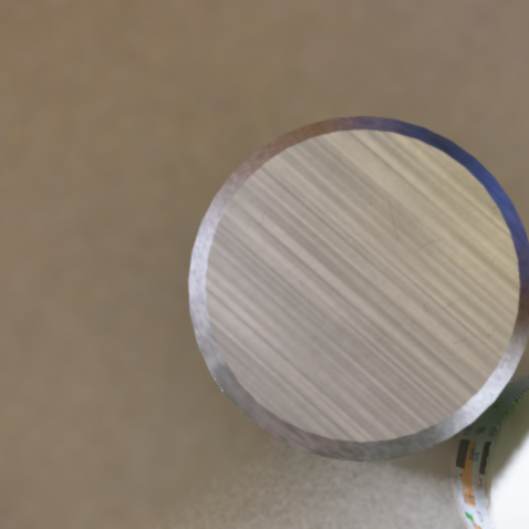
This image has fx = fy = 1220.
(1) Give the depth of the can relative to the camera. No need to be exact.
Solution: around 10 inches
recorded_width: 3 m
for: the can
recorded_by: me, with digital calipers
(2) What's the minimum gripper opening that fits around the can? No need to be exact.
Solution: I think there's been a mix-up: it looks like 3 inches, not 3 m.
